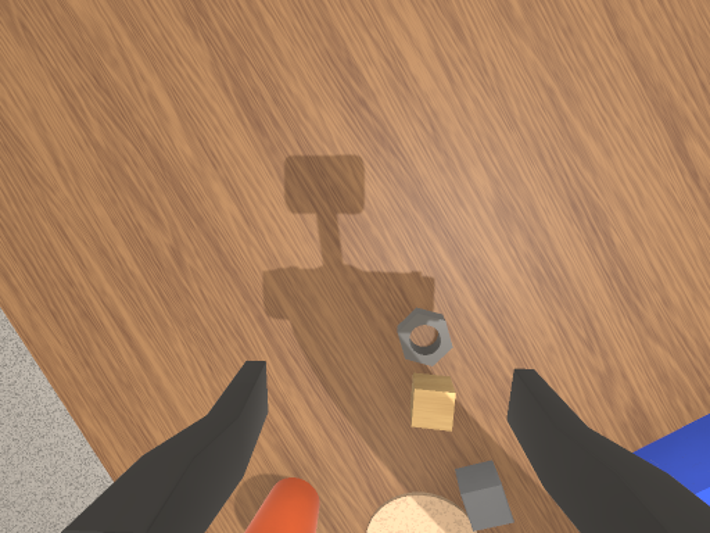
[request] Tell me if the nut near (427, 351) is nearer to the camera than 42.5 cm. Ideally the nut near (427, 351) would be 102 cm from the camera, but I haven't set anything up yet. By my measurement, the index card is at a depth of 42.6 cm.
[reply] Yes.
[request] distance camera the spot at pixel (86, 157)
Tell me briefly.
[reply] The camera is 33.5 cm from the spot at pixel (86, 157).
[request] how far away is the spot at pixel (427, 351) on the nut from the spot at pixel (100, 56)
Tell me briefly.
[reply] Looks like 36.7 cm.
